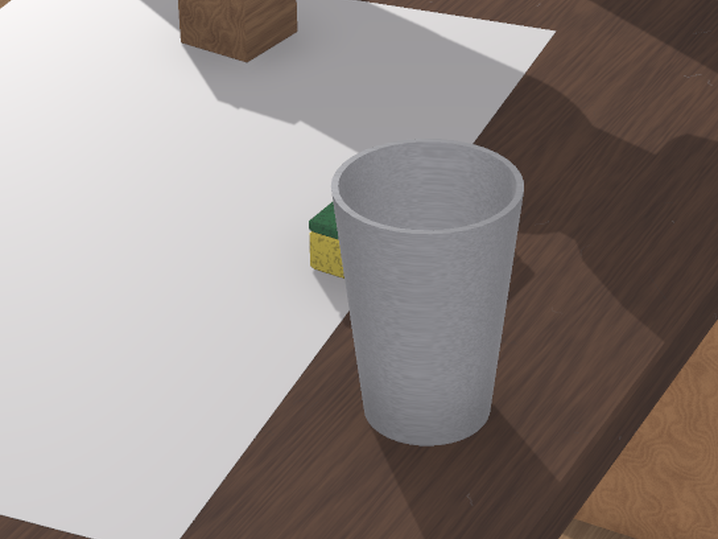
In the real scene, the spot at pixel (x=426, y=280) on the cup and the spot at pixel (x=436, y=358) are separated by 0.042m, point to point.
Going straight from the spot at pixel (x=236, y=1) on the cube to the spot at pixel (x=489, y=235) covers 0.409m.
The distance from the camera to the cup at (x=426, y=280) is 0.823m.
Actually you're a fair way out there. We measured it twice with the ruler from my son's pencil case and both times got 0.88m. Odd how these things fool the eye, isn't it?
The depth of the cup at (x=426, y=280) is 0.88m.
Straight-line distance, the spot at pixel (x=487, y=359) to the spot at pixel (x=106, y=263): 0.253m.
